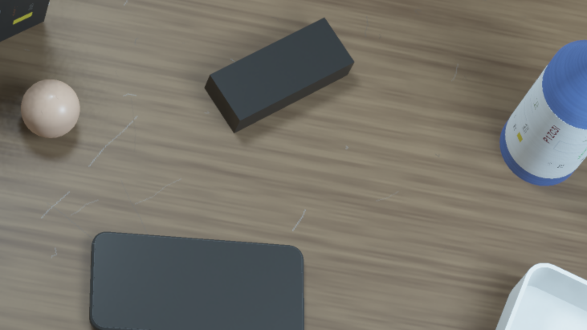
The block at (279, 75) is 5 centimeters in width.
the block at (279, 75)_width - 5 centimeters
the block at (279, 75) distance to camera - 193 centimeters
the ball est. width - 4 centimeters
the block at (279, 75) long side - 12 centimeters
